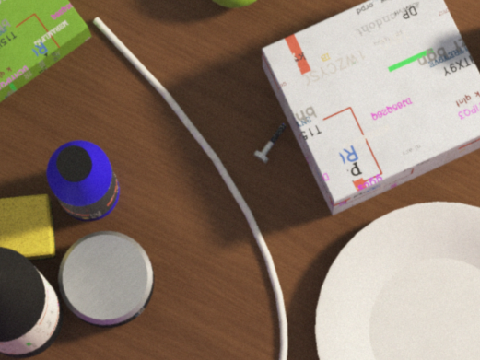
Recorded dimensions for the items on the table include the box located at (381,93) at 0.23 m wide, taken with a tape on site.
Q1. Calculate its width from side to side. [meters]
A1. 0.23 m wide.

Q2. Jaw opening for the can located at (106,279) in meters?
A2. 0.11 m wide.

